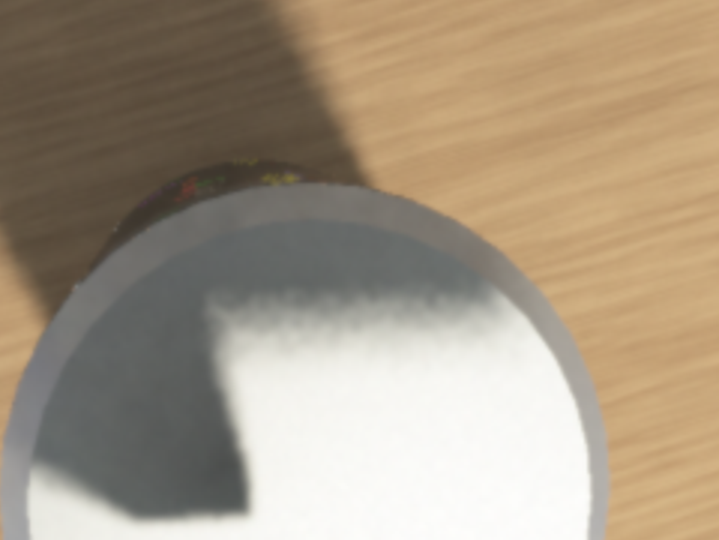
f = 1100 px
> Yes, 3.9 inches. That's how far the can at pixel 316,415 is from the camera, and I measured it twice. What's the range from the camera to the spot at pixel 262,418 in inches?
The depth is 3.9 inches.
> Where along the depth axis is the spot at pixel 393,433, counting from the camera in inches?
That's 4 inches.
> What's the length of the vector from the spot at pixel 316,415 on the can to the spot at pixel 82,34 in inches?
3.8 inches
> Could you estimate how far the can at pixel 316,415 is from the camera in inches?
Based on your figure, 3.9 inches.
